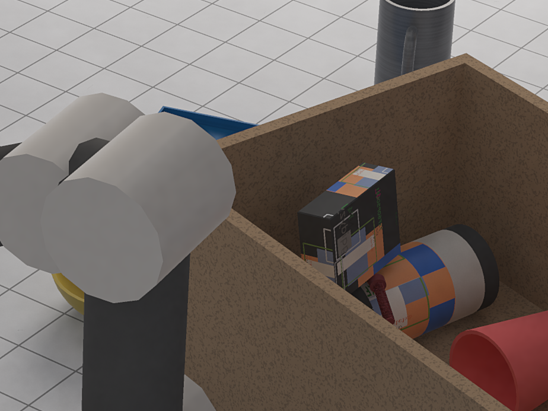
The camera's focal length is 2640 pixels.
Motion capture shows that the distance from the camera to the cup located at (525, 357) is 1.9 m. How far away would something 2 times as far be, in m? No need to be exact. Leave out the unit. 3.8
